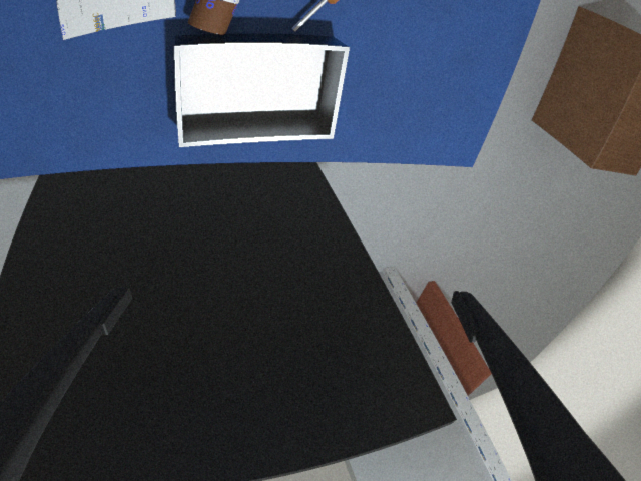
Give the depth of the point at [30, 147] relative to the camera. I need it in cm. 28.3
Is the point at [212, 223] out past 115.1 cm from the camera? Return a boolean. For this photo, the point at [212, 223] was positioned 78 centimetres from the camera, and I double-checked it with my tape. false
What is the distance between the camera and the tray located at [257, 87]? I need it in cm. 31.8
